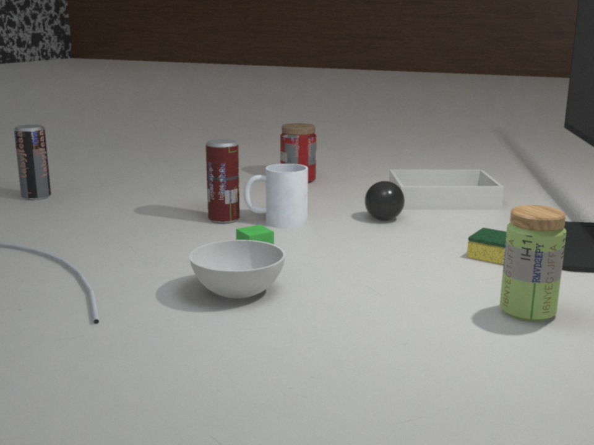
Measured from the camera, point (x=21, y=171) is 130 cm away.
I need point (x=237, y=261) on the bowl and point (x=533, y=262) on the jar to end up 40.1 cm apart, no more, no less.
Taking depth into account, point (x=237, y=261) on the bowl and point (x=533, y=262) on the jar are 37.1 cm apart.
